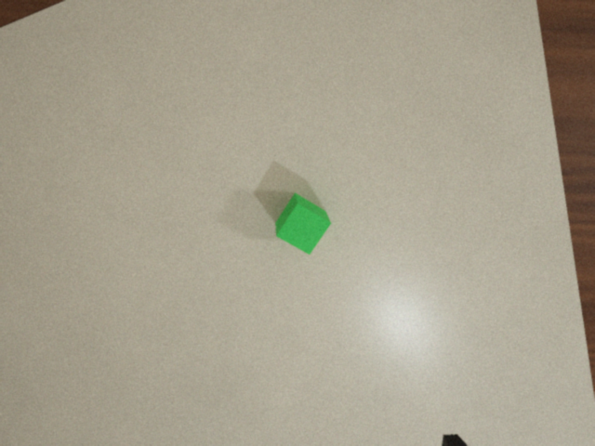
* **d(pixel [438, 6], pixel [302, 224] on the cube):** 0.12 metres
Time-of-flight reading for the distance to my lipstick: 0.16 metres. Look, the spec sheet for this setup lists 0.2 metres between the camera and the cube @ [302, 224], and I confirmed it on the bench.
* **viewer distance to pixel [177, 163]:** 0.21 metres
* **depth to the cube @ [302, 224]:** 0.2 metres
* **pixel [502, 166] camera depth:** 0.22 metres
